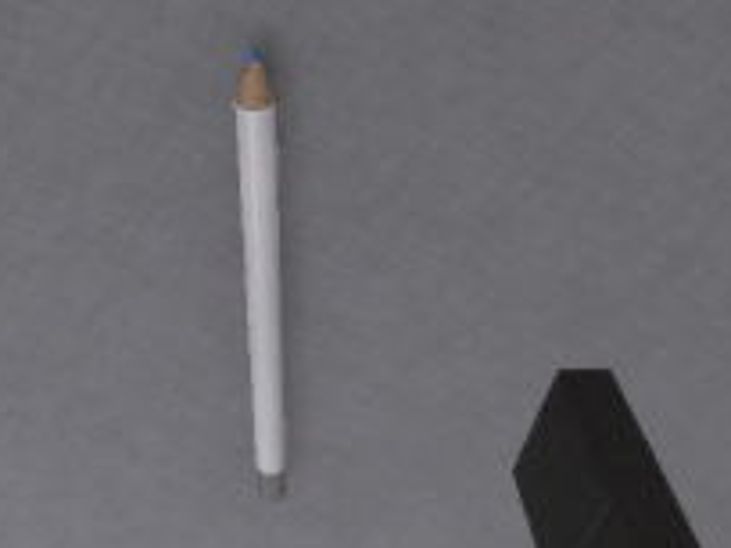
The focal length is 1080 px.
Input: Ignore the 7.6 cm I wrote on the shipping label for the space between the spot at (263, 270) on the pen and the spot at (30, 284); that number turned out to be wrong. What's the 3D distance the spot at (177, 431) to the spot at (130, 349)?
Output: 3.5 cm
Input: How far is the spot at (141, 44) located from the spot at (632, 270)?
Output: 12.7 cm
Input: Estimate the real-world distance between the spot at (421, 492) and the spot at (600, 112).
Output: 13.4 cm
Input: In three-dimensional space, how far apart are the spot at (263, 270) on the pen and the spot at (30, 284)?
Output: 5 cm
